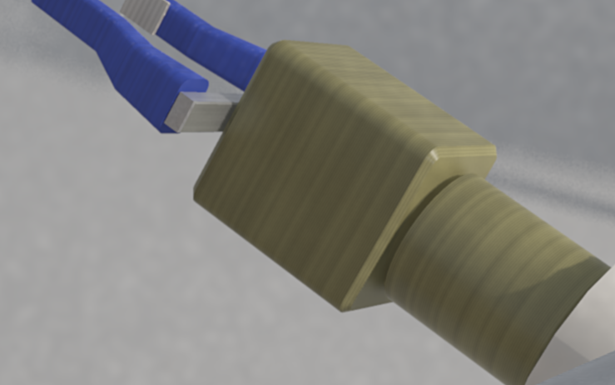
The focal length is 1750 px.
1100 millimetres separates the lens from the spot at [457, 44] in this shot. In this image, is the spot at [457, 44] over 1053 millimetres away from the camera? Yes.
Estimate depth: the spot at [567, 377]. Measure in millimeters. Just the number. 308
